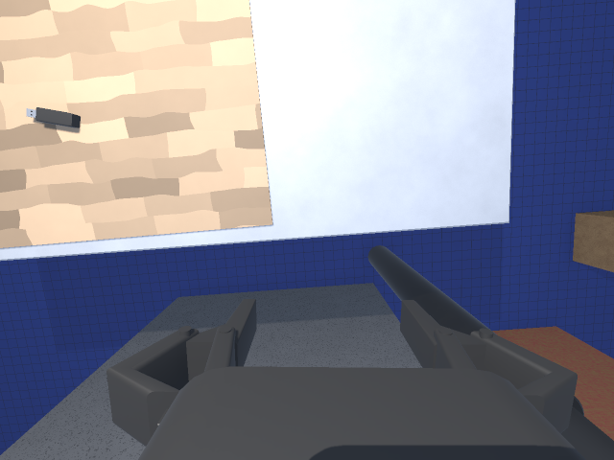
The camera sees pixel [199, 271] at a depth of 121 cm.
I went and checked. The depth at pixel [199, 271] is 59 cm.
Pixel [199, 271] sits 59 cm from the camera.
